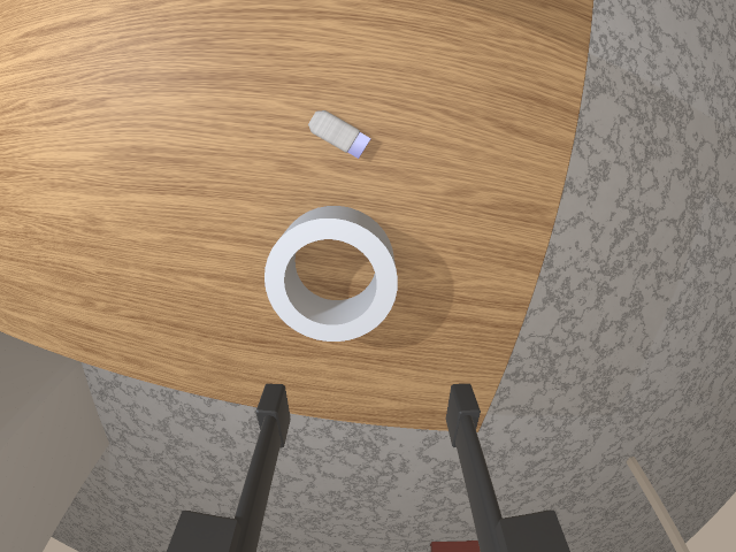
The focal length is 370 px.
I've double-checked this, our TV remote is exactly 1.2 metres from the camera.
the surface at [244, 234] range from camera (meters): 0.335
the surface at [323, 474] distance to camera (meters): 1.617
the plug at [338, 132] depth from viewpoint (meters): 0.29
